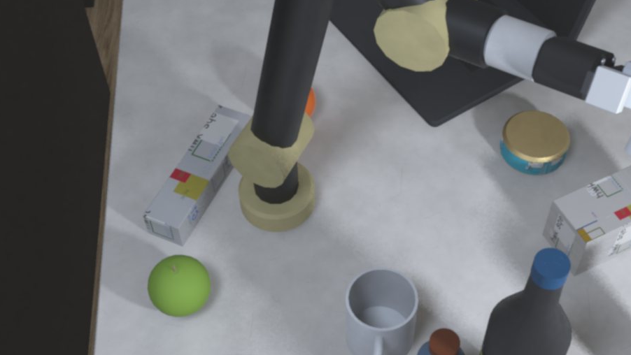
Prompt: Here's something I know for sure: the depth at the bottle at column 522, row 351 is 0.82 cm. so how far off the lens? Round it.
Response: Roughly 0.82 m. The 0.82 cm figure must have the wrong number or unit.

